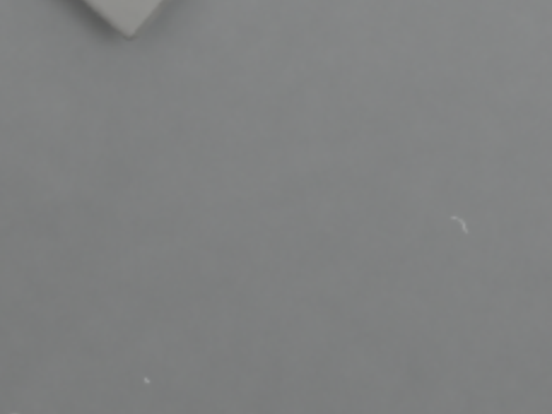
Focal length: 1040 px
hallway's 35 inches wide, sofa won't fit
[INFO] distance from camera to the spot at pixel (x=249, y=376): 13.8 inches
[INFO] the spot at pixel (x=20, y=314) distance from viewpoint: 13.1 inches
